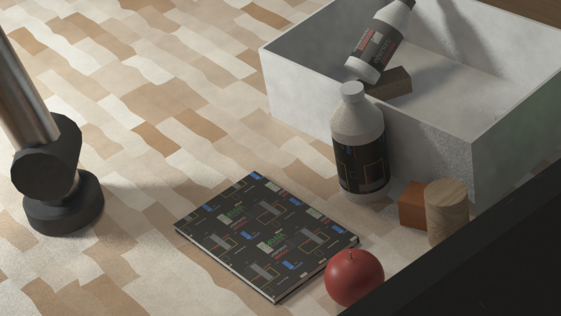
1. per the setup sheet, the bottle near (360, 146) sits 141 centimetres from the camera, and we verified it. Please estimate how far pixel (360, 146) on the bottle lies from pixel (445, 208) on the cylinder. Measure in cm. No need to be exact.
15 centimetres
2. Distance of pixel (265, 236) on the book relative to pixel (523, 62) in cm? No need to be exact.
45 centimetres
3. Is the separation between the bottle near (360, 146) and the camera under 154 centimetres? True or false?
True
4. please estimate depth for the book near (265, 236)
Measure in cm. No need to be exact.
143 centimetres
